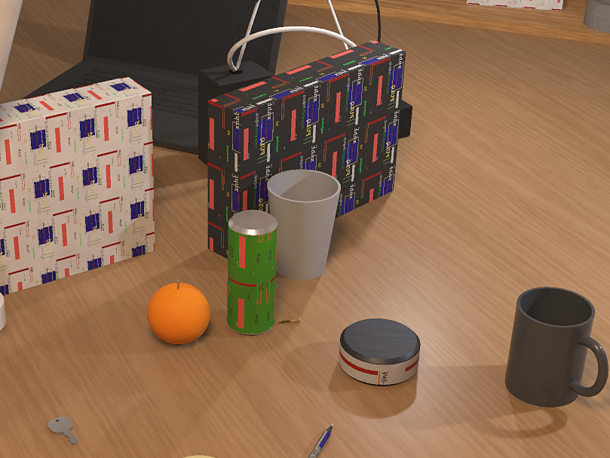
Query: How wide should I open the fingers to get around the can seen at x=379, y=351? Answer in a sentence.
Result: The physical width of the can seen at x=379, y=351 comes out to 82mm.
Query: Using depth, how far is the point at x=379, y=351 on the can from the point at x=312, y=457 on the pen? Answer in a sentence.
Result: Going straight from the point at x=379, y=351 on the can to the point at x=312, y=457 on the pen covers 161mm.
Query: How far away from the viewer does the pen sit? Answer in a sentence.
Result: The pen is at a depth of 1177mm.
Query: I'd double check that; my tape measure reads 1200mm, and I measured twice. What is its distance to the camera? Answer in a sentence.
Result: The range from the camera to the pen is 1200mm.
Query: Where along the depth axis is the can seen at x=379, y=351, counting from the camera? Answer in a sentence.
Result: The can seen at x=379, y=351 is at a depth of 1306mm.
